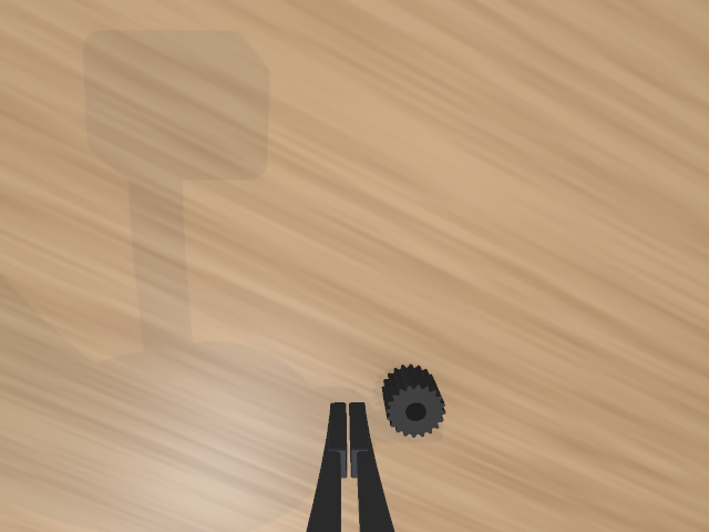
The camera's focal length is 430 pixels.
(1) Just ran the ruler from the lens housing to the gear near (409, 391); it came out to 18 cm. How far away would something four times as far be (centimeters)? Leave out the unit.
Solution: 72
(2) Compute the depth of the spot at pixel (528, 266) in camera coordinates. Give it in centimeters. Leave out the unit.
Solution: 18.8
